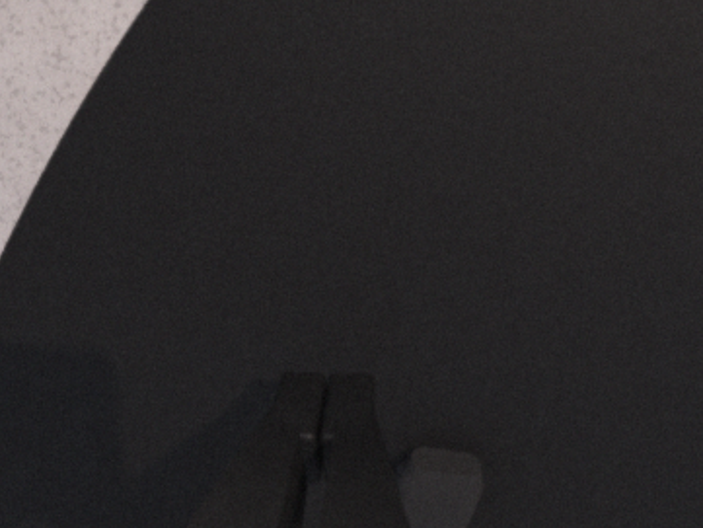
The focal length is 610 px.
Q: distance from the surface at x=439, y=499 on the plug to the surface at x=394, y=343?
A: Roughly 4 cm
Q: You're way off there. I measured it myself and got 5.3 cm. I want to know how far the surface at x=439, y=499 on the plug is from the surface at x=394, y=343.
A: 5.3 cm
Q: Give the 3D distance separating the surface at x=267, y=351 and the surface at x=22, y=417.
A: Roughly 10.8 cm
